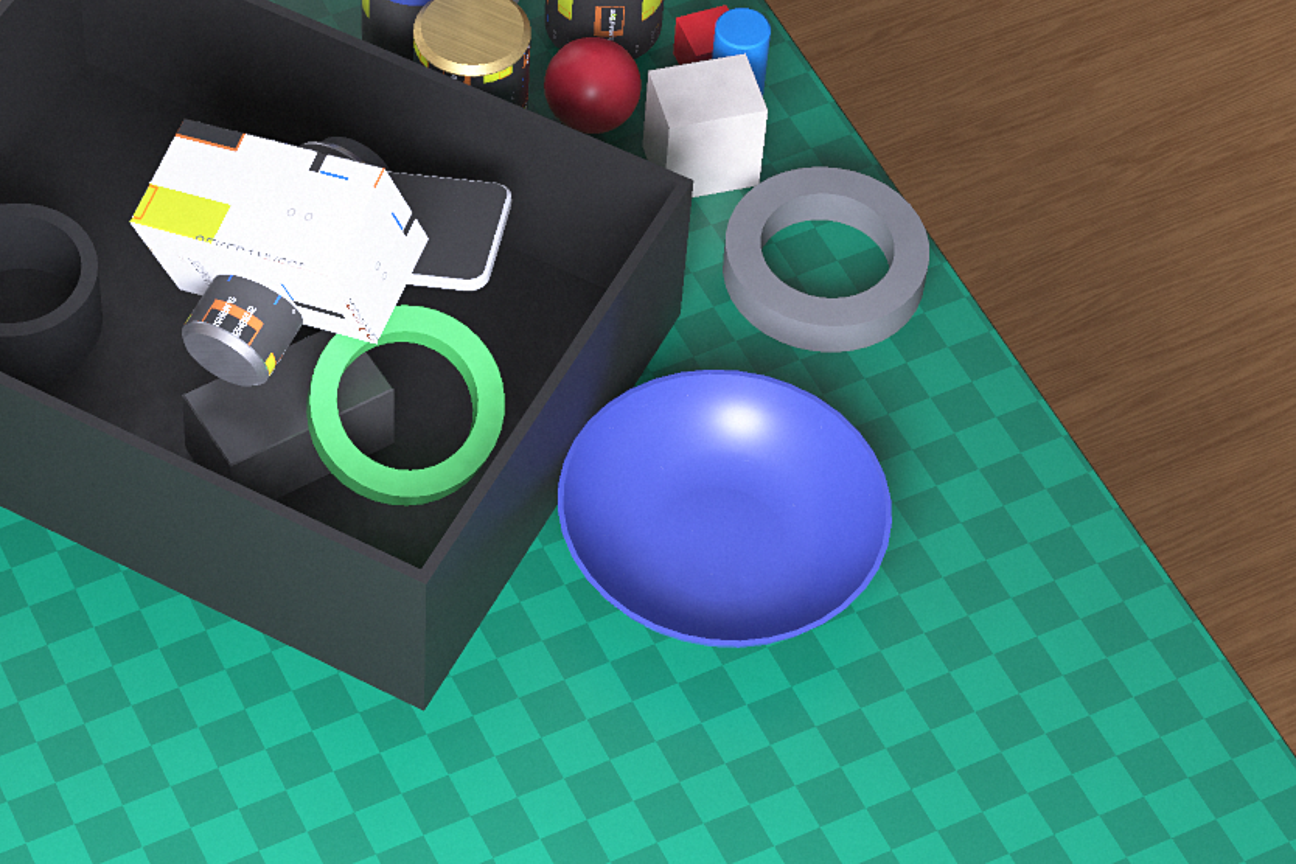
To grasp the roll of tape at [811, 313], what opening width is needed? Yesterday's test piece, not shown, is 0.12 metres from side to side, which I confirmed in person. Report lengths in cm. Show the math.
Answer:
Depth ≈ 216.4 cm
Edges: (724, 242), (925, 276)
Size in the image = √((925 - 724)² + (276 - 242)²) = 204 px
Focal length ≈ 3820 px
Physical size = depth × size in the image / focal length = 216.4 × 204 / 3820 = 11.6 cm
